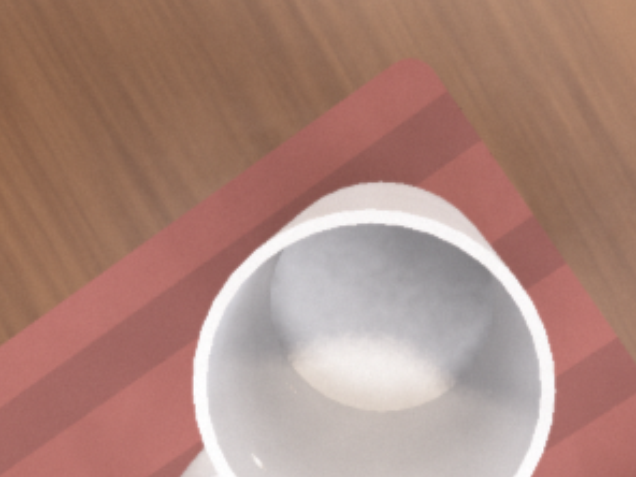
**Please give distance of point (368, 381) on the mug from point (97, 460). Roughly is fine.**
11 cm

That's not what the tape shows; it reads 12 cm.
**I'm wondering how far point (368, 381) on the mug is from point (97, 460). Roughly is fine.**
12 cm

